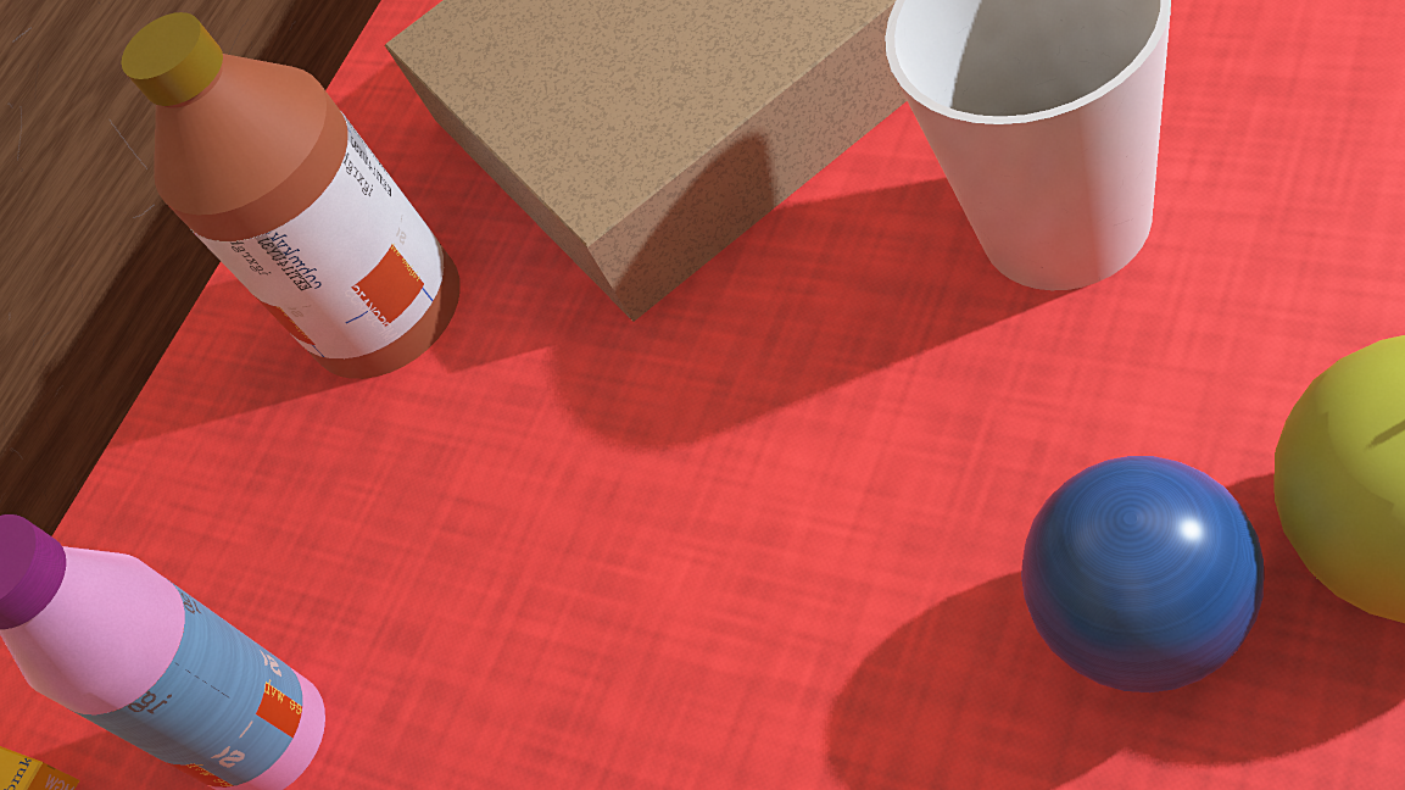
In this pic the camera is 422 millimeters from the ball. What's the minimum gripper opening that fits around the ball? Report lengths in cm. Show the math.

Distance = 42.2 cm (as stated)
Edges: (1021, 574), (1263, 574)
Size in the image = 1263 - 1021 = 242 px
Focal length: about 1520 px
Physical size = distance * size in the image / focal length = 42.2 * 242 / 1520 = 6.7 cm
